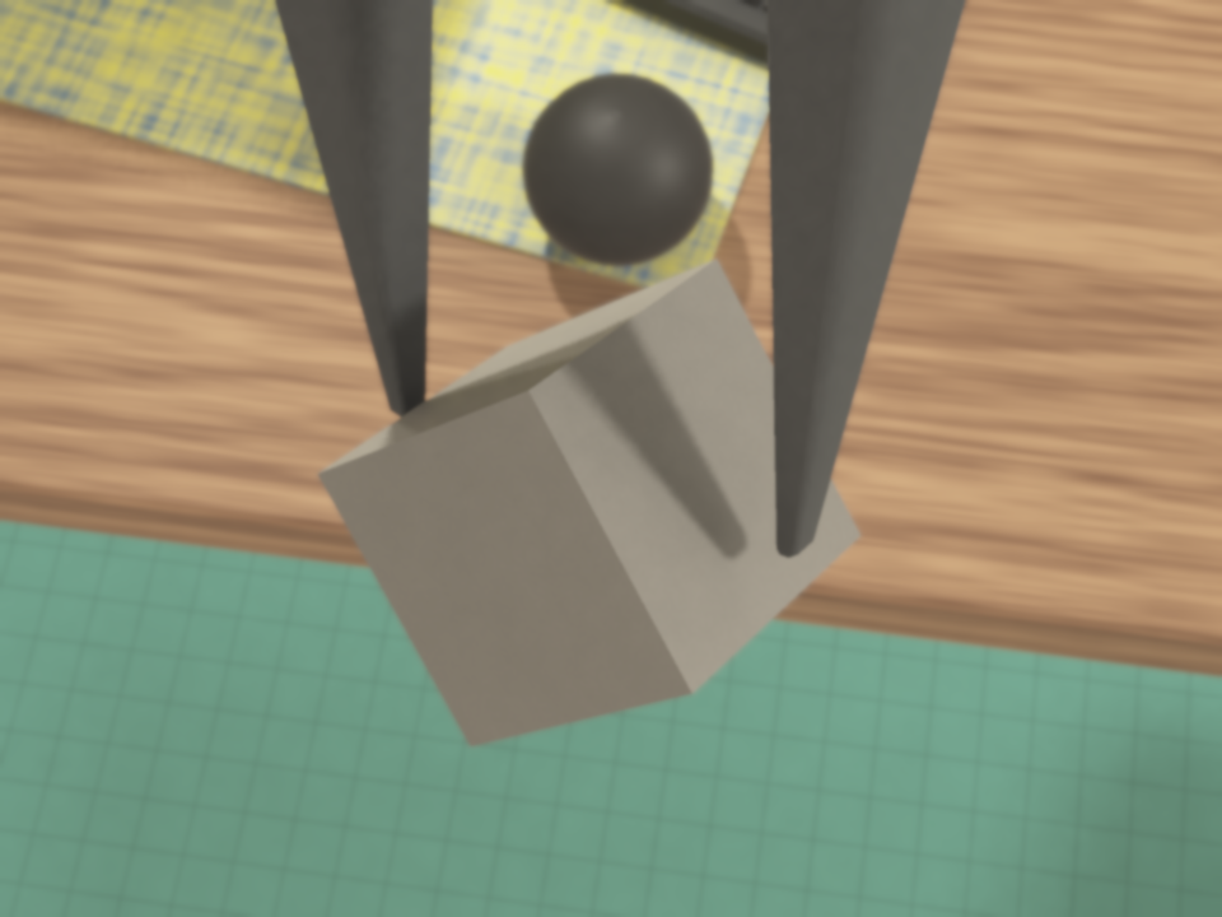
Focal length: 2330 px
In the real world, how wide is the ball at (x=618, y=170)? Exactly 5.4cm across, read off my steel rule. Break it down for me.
Actual size: about 5.4 cm (given)
There's nothing to calculate: the width is 5.4 cm.
